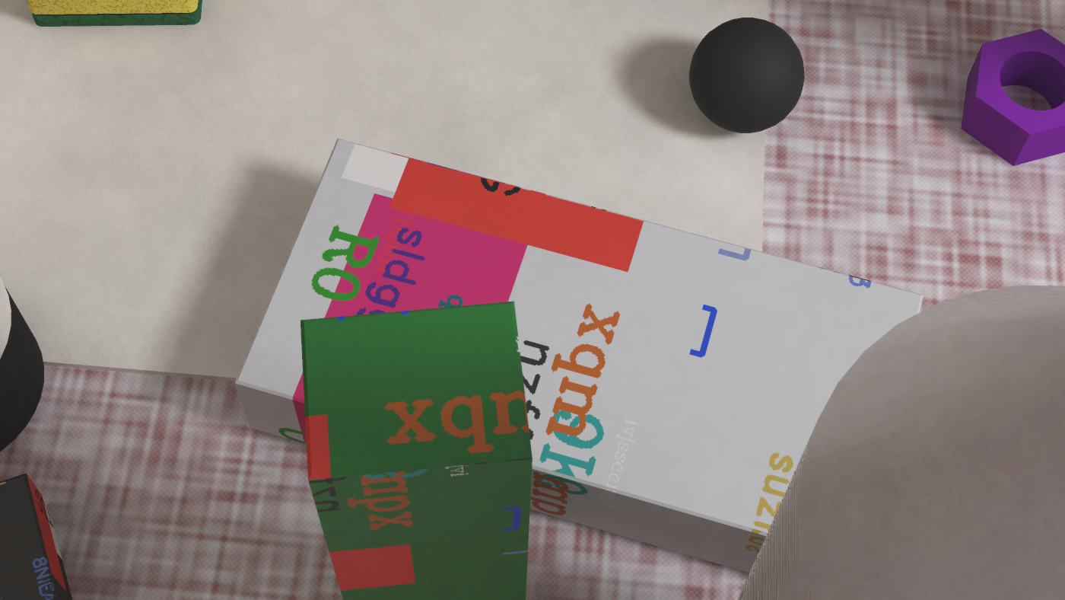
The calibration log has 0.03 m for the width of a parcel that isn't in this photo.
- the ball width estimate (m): 0.04
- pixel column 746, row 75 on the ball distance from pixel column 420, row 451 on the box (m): 0.26
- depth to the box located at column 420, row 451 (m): 0.31
